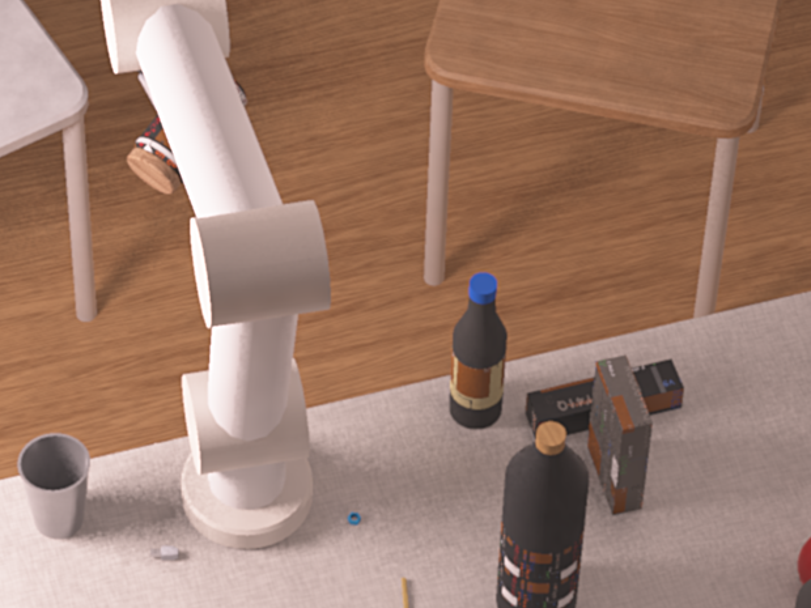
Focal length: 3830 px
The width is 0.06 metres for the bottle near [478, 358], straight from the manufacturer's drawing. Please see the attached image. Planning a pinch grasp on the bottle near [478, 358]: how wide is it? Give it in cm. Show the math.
True size = 6.0 cm (your figure)
No estimate is needed, so the answer is 6.0 cm.
